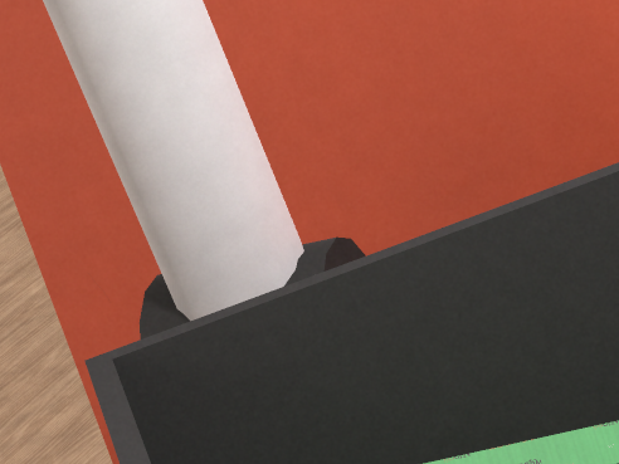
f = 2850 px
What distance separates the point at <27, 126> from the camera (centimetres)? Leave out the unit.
205

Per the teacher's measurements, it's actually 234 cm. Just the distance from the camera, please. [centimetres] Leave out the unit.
234

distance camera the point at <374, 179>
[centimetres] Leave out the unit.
219

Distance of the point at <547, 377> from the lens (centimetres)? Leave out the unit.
169

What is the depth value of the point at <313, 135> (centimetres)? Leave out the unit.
220

